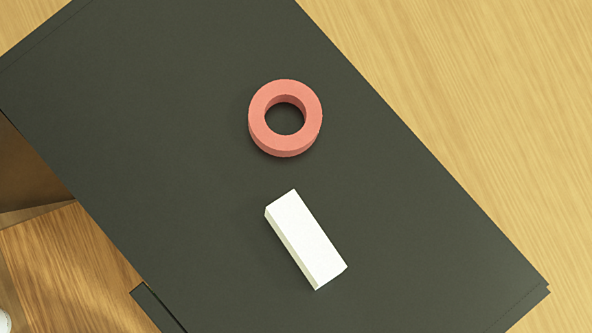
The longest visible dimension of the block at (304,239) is 6.9cm.
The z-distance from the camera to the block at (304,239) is 63.4cm.
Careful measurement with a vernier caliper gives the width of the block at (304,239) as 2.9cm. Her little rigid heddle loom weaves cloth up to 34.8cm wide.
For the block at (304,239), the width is 2.9cm.
